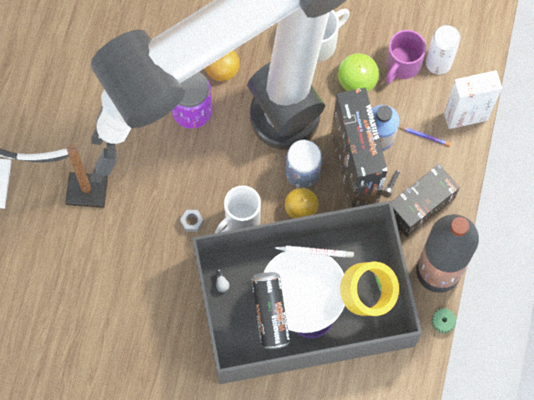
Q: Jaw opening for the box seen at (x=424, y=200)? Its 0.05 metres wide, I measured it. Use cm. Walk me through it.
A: Real span = 5.0 cm (your figure)
Answer: 5.0 cm
